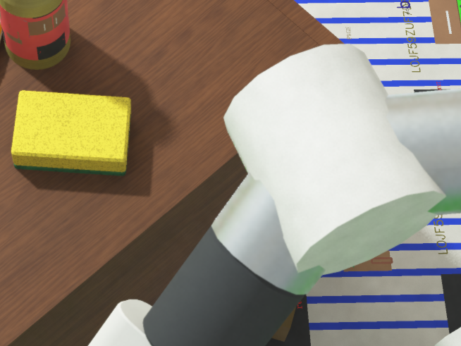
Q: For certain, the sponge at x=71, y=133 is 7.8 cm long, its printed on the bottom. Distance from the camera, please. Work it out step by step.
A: Actual size ≈ 7.8 cm, as given
Endpoints: (14, 129), (128, 136)
Size in the image = sqrt((128 - 14)^2 + (136 - 129)^2) = 114 px
Focal length ≈ 1070 px
Depth = focal length * actual size / size in the image = 1070 * 7.8 / 114 = 73.2 cm
